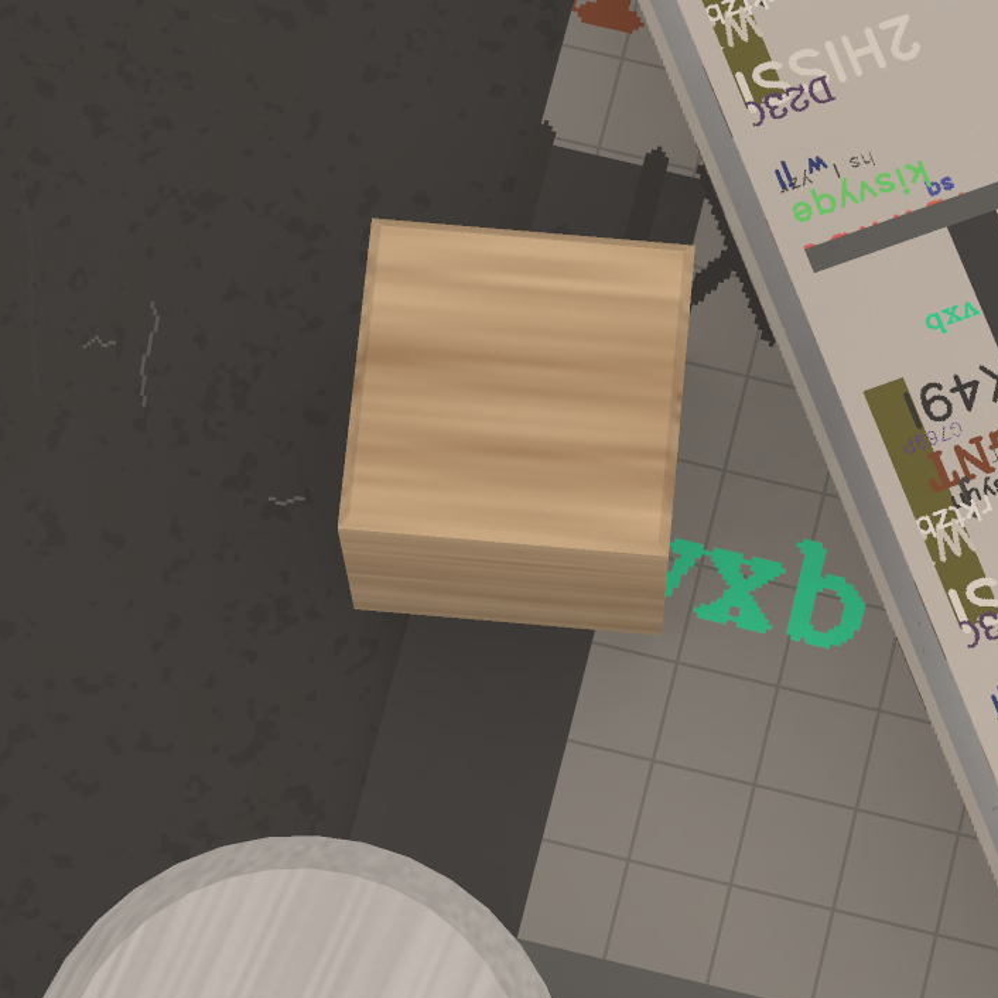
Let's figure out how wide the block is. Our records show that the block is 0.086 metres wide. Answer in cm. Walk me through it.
True size = 8.6 cm, as given
Answer: 8.6 cm
